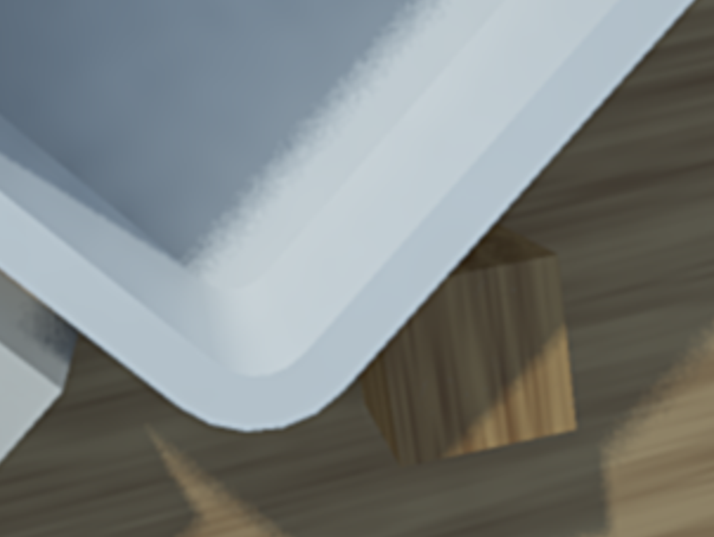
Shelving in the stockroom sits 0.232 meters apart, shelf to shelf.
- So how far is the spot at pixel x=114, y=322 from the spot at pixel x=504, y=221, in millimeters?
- 91 mm
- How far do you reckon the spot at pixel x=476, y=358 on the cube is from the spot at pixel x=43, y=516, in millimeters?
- 91 mm
